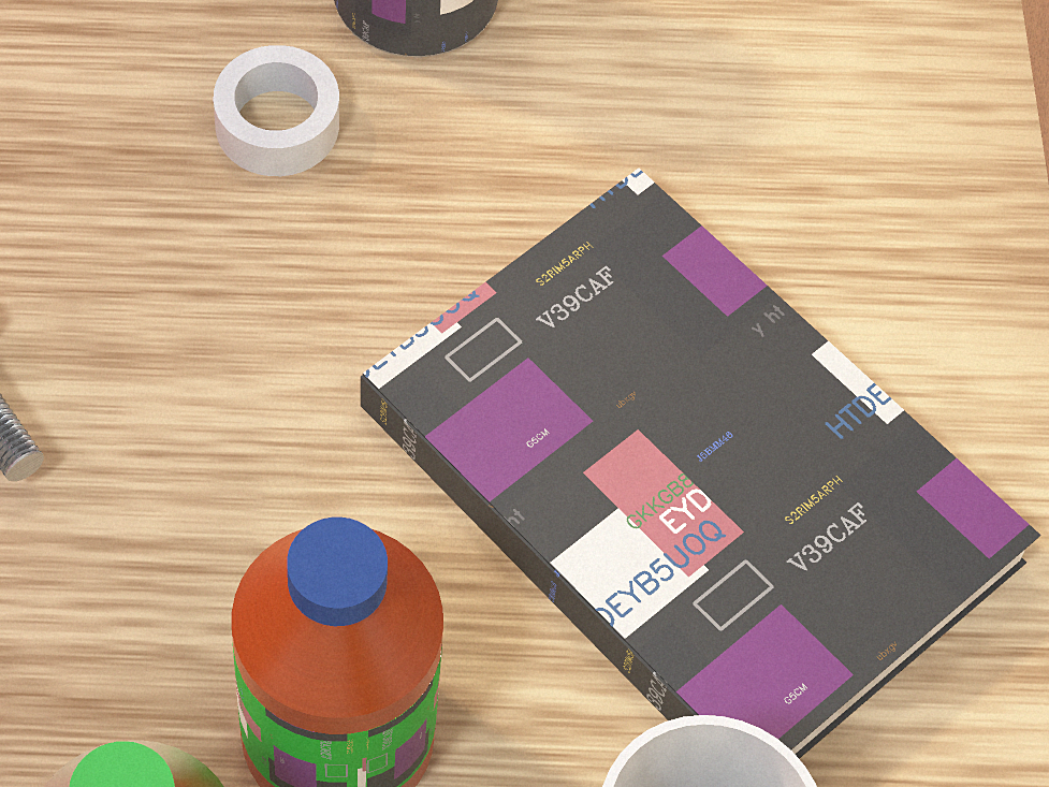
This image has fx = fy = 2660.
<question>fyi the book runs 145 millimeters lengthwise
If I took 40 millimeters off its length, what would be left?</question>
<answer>That comes to 105 millimeters.</answer>
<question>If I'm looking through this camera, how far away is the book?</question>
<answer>It's 669 millimeters away.</answer>
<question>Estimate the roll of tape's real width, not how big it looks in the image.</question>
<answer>34 millimeters wide.</answer>
